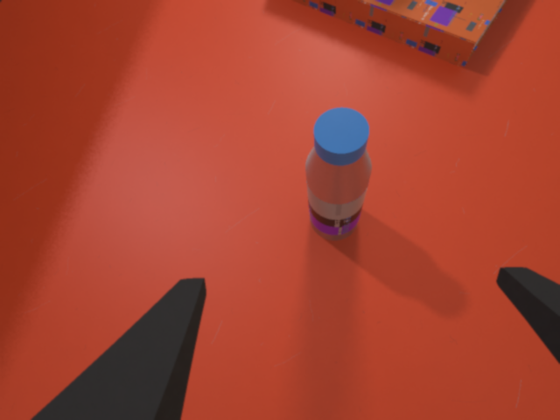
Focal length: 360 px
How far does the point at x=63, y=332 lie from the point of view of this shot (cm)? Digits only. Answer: 30.4
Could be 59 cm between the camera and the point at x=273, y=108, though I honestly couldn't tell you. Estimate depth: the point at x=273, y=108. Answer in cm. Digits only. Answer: 36.9
